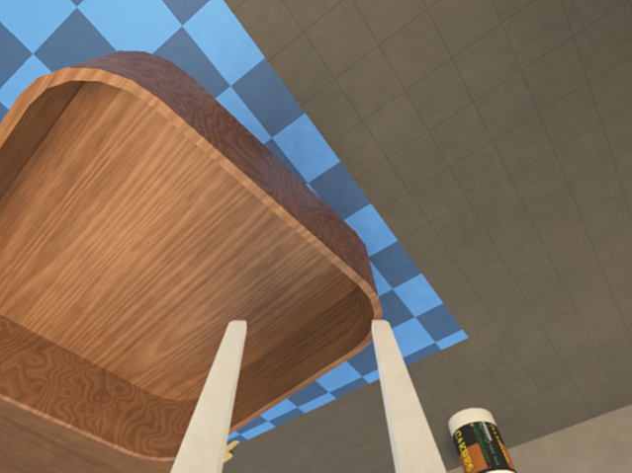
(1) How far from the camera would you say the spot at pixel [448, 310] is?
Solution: 34.3cm
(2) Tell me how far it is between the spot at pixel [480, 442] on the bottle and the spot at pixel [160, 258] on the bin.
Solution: 35.1cm
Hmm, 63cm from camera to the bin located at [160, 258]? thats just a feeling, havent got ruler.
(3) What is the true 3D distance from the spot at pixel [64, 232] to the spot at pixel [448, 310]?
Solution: 31.3cm
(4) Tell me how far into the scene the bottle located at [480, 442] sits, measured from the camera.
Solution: 39cm
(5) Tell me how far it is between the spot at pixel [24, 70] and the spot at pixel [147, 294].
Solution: 17.5cm
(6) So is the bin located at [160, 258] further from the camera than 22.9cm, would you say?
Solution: yes
